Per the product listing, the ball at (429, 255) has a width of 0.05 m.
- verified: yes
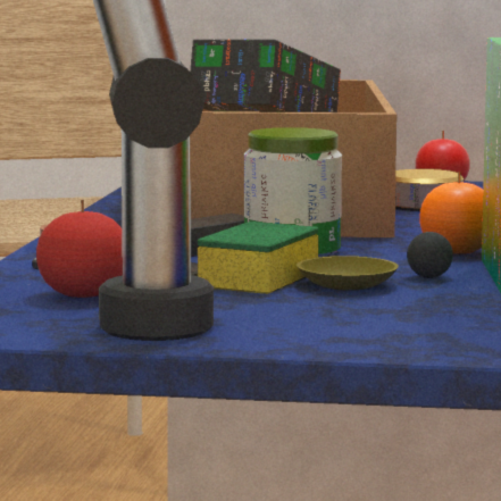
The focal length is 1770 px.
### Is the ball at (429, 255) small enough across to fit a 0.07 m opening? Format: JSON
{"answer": true}

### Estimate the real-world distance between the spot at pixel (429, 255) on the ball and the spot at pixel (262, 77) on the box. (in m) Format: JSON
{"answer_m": 0.47}

